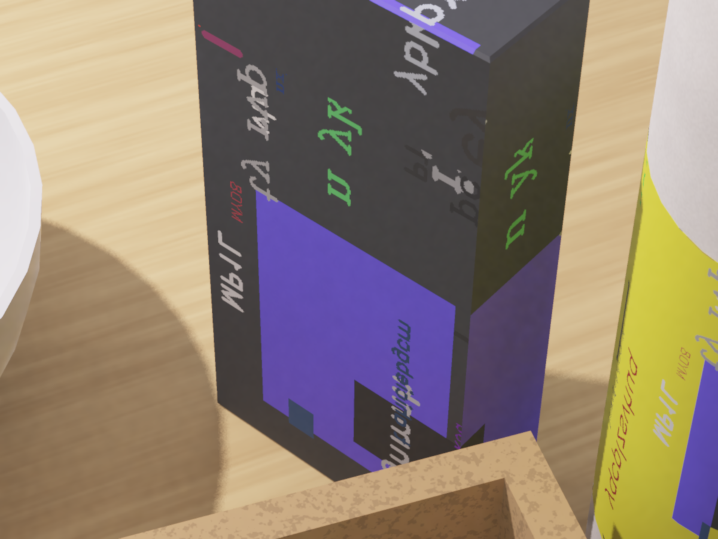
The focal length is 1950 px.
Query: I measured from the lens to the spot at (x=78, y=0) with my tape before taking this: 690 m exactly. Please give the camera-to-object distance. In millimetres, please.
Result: Roughly 688 millimeters. The 690 m figure must have the wrong number or unit.
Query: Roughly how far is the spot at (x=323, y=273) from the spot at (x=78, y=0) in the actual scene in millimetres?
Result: 244 millimeters
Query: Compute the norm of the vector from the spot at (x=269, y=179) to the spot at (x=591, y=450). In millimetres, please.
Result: 135 millimeters
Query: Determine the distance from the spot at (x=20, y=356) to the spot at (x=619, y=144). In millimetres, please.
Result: 208 millimeters
